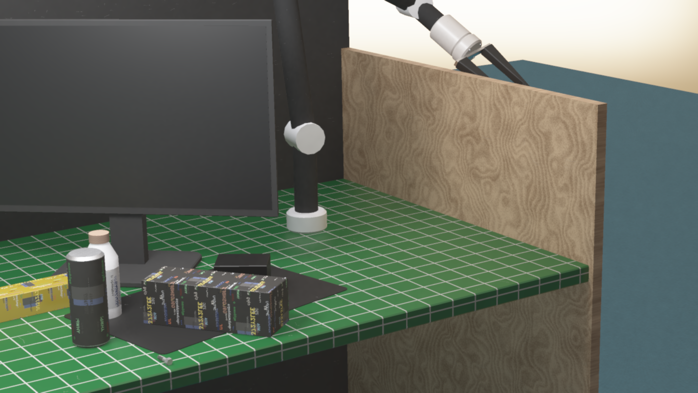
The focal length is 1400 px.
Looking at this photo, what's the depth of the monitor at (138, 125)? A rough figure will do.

7 ft

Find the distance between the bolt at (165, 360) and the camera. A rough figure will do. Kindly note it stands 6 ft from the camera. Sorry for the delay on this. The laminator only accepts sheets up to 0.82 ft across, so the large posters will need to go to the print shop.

6 ft

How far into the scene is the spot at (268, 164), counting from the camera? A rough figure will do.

7 ft

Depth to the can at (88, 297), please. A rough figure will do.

6 ft

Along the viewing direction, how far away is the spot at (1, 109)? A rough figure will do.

7 ft

